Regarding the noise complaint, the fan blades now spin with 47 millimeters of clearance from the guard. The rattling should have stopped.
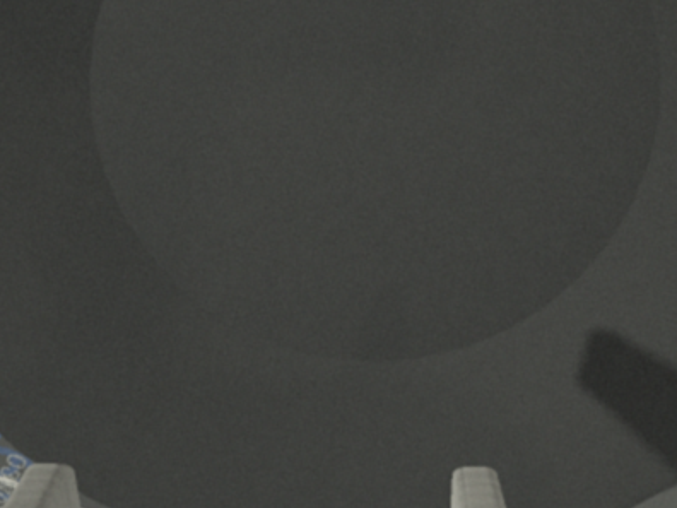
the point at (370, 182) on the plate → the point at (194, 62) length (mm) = 42
